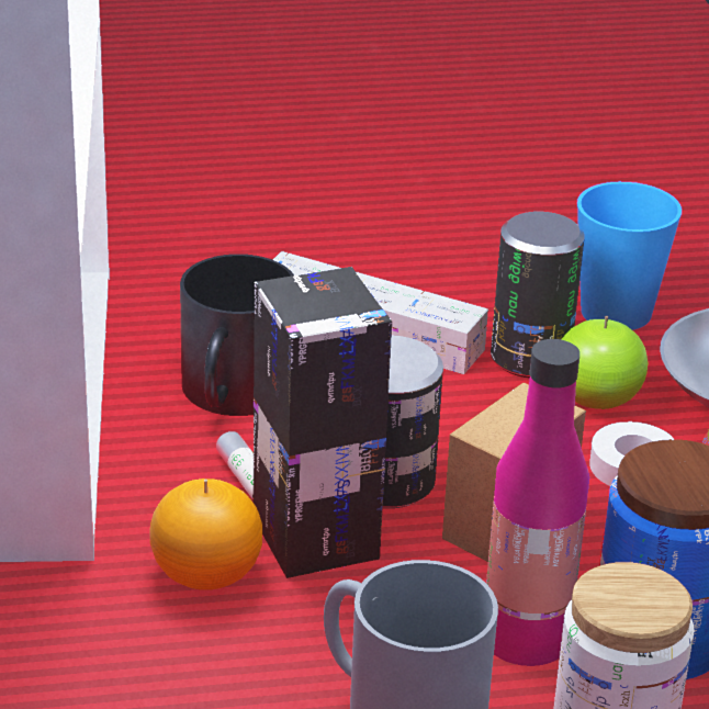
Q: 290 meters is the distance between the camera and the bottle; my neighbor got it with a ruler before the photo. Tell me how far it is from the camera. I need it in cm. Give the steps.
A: 290 meters can't be right, so I'll go by the picture.
Actual size ≈ 5.9 cm
Opposite edges: (493, 497), (585, 506)
Apparent size = √((585 − 493)² + (506 − 497)²) = 92 px
Focal length ≈ 2070 px
Distance = focal length × actual size / apparent size = 2070 × 5.9 / 92 = 132.8 cm
